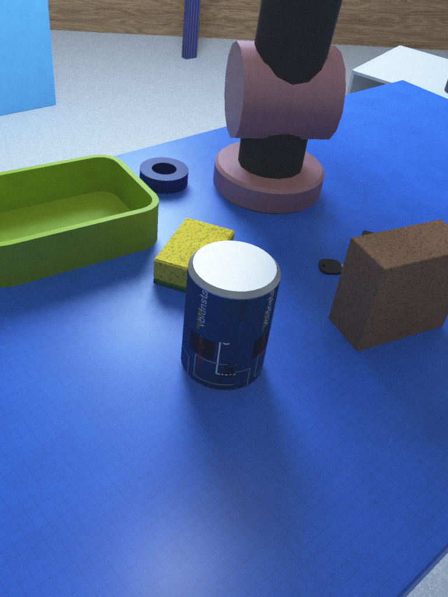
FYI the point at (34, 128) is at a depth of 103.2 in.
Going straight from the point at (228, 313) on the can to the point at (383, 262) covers 6 in.
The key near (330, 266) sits 26.3 in from the camera.
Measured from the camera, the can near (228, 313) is 18 in away.
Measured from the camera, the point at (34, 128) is 103.2 in away.
